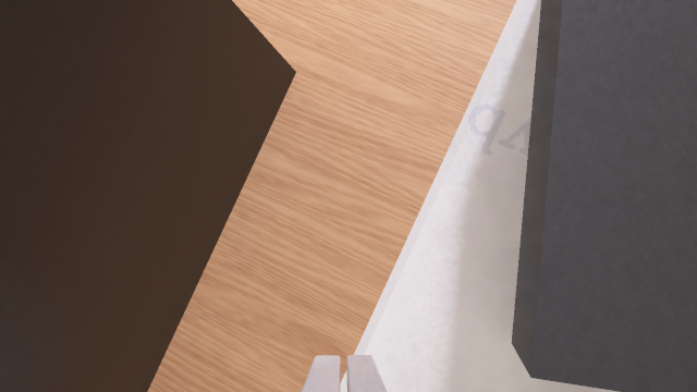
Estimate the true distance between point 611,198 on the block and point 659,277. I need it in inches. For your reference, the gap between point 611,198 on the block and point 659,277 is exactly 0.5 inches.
0.5 inches

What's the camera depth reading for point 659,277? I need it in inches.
approximately 3.1 inches

